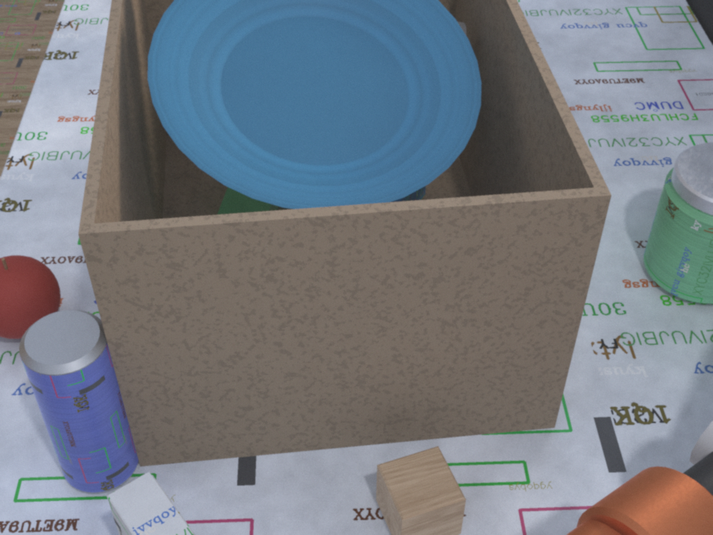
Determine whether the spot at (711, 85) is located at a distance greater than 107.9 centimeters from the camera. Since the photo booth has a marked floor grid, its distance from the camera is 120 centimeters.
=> yep
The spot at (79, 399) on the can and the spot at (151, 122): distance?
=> 37.7 centimeters
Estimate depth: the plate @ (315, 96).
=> 81.2 centimeters
